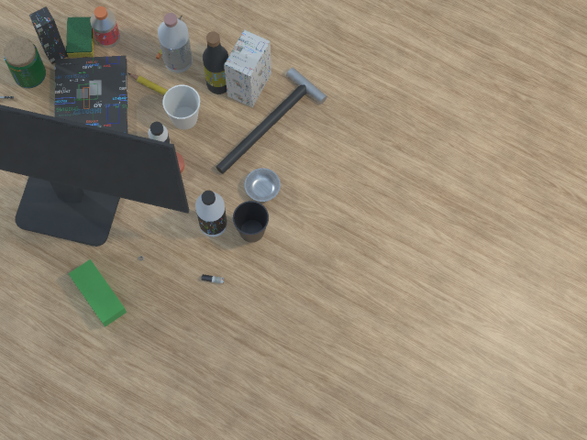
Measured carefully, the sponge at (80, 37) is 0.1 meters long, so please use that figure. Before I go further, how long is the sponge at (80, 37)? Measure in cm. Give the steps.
Real size = 10.0 cm (given)
Answer: 10.0 cm
